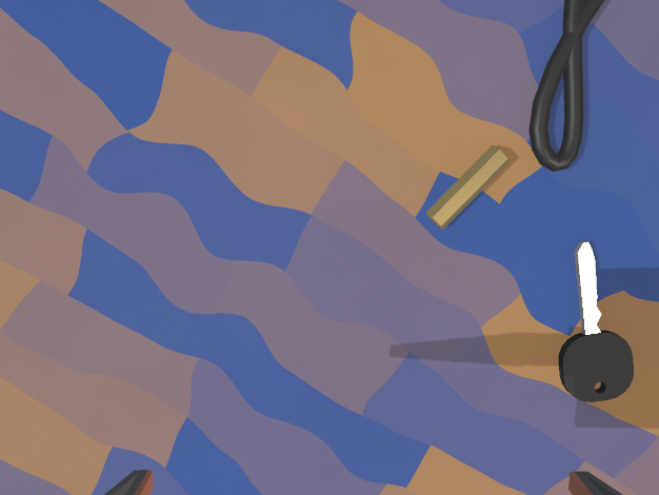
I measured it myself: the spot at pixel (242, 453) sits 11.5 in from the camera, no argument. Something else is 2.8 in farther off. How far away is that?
14.3 in
